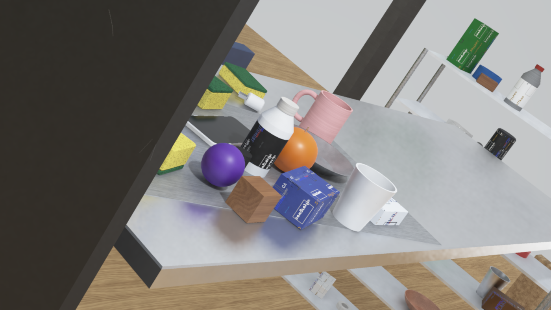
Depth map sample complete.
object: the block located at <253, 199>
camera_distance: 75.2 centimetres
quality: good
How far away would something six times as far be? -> That comes to 451.2 centimetres.
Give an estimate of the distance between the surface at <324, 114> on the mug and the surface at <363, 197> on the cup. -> Straight line: 23.8 centimetres.
